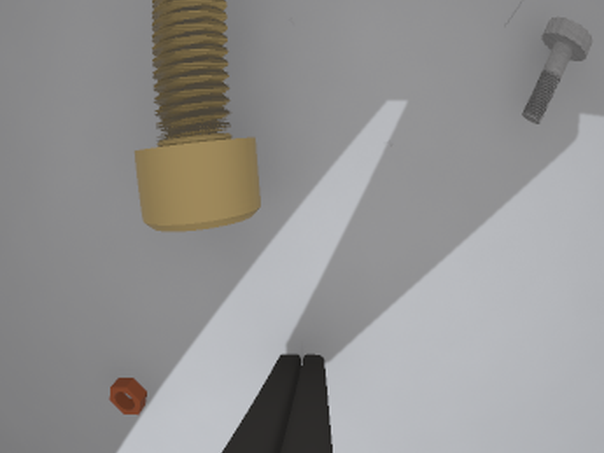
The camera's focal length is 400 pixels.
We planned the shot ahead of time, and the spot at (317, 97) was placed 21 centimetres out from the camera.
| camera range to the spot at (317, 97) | 21 centimetres |
